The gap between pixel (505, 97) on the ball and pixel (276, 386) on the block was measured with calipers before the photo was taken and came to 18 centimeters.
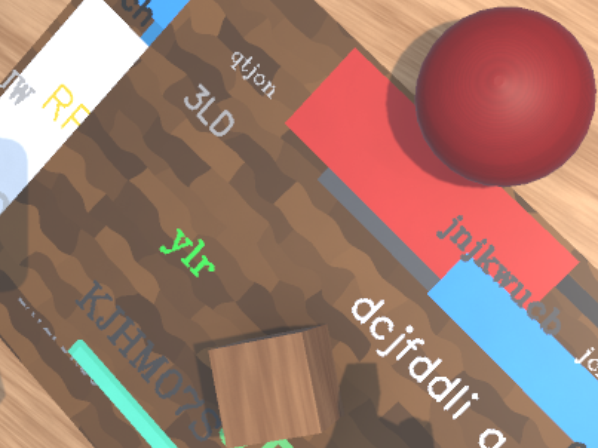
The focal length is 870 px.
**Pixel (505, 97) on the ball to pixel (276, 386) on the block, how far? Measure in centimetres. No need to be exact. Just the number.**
18

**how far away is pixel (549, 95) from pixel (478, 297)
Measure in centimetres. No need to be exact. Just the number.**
13

